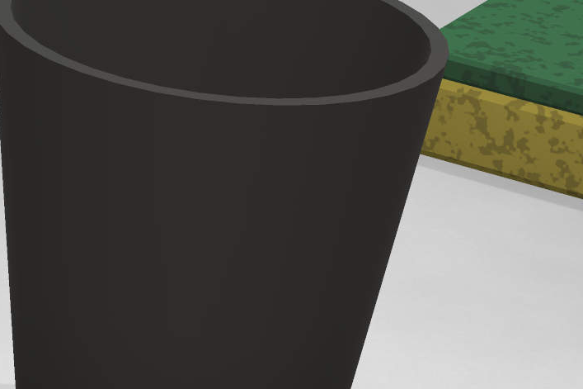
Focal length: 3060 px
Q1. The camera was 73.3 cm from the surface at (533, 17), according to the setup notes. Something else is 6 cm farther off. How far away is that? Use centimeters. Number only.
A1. 79.3

